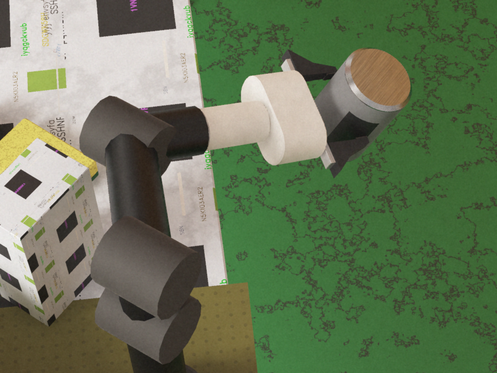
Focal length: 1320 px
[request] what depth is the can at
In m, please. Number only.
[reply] 1.27
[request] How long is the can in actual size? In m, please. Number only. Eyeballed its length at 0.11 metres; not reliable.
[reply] 0.1
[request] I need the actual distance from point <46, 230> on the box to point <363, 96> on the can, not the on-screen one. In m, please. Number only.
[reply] 0.33
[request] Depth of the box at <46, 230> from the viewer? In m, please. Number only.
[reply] 1.22
